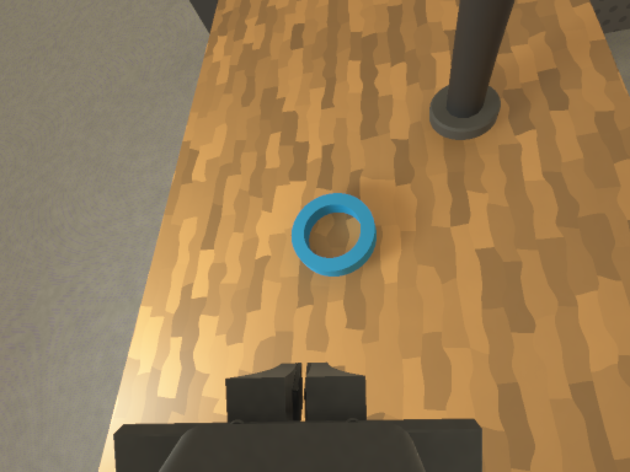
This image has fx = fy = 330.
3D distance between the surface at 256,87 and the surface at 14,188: 97.6 in.
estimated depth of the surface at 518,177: 16.2 in.
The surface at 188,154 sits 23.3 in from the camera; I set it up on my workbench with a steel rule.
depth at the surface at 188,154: 23.3 in.
